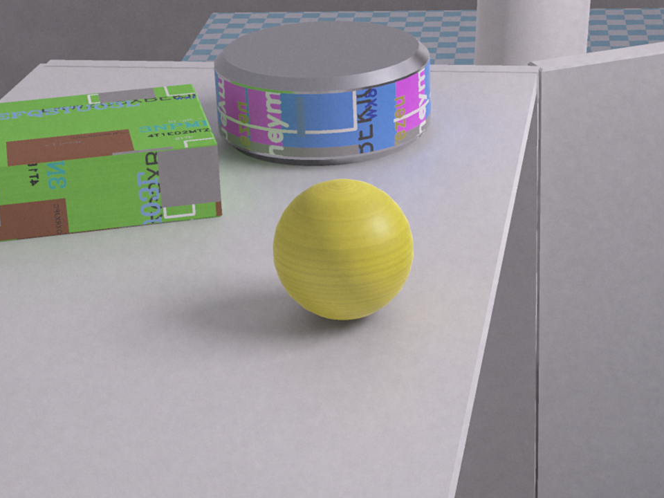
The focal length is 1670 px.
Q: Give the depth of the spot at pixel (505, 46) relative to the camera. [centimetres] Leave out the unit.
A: 91.3
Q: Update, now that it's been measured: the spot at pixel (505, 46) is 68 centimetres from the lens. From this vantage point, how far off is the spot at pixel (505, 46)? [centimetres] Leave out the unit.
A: 68
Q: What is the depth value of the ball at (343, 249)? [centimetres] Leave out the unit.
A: 36.3
